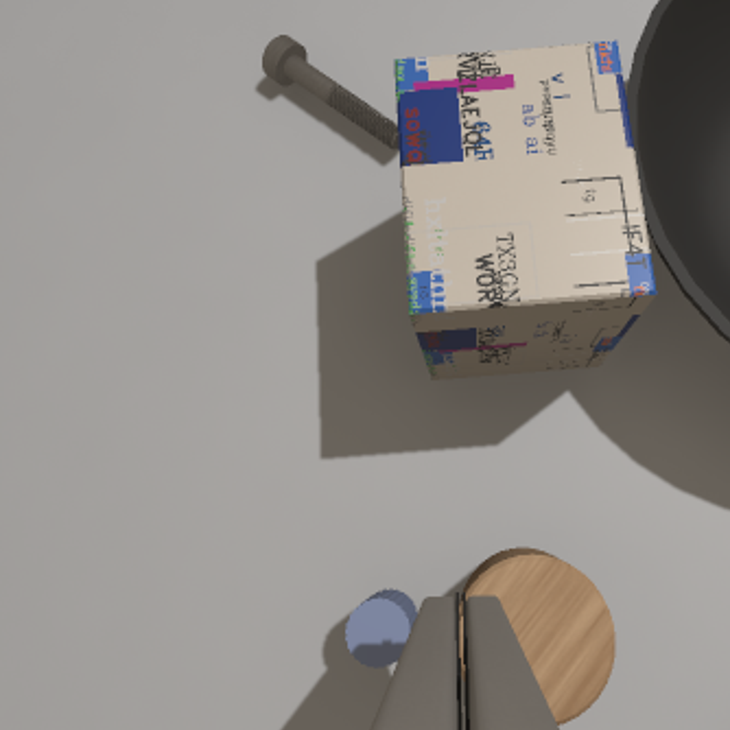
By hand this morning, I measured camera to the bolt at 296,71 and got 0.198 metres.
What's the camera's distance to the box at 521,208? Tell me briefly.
Seen from the camera, the box at 521,208 lies at a depth of 0.121 metres.

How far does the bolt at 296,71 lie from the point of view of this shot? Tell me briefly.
The bolt at 296,71 has a depth from the camera of 0.198 metres.

